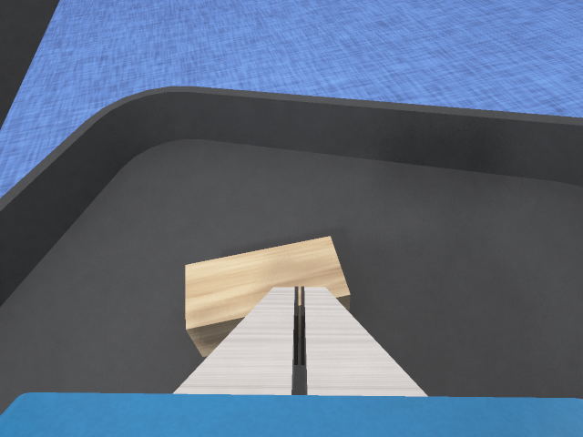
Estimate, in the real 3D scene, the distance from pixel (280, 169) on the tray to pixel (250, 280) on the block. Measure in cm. ~9.6 centimetres
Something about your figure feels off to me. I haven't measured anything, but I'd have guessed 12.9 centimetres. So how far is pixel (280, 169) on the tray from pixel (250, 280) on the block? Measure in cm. ~9.6 centimetres
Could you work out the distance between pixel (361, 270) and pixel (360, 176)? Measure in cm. ~6.5 centimetres
